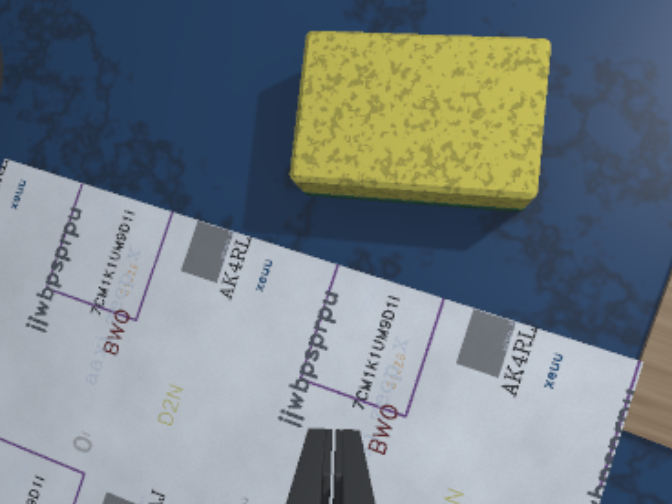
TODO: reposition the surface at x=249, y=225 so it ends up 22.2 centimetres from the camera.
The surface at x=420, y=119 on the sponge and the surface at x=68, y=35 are 18.1 centimetres apart.
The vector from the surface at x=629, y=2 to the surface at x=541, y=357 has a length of 15.2 centimetres.
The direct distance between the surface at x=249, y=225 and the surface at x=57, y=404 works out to 11.9 centimetres.
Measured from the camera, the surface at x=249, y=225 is 25.6 centimetres away.
